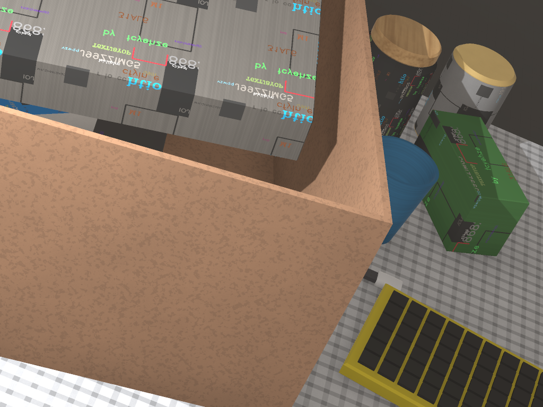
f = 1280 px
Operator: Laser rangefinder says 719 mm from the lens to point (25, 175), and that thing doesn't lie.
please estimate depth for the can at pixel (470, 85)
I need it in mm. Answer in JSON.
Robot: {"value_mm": 1131}
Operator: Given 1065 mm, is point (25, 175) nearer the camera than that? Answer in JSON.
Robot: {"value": true}
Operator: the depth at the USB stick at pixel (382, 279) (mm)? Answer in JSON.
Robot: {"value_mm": 994}
